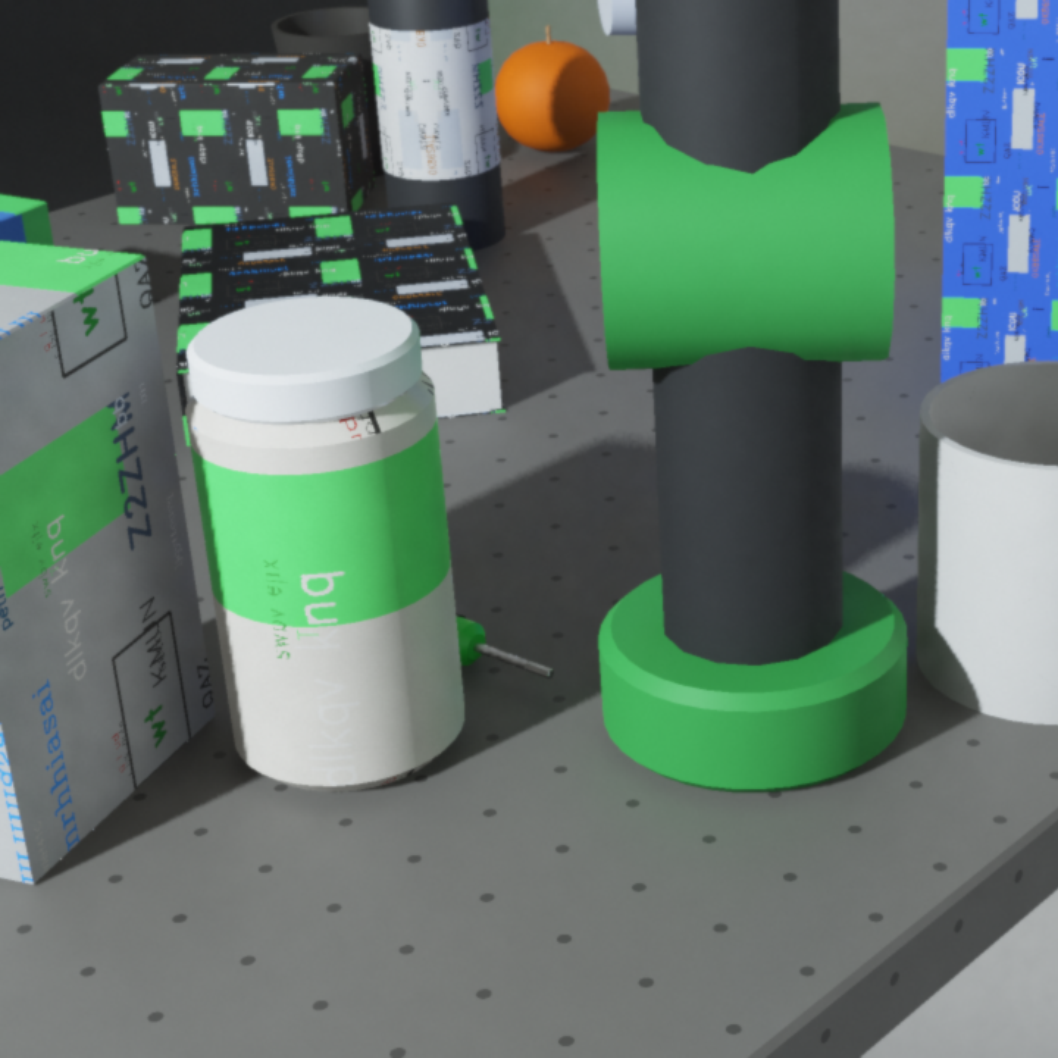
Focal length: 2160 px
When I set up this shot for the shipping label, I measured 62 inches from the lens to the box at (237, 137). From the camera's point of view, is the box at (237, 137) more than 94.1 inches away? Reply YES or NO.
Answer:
NO
